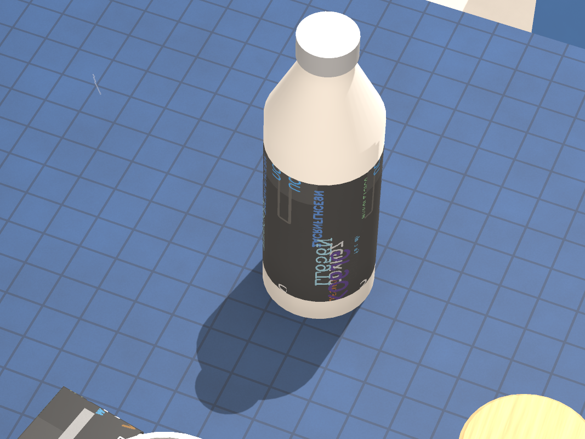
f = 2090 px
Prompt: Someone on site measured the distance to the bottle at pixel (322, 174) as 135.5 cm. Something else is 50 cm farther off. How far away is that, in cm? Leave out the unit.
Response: 185.5

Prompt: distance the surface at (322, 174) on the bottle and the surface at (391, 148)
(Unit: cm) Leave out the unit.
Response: 23.2

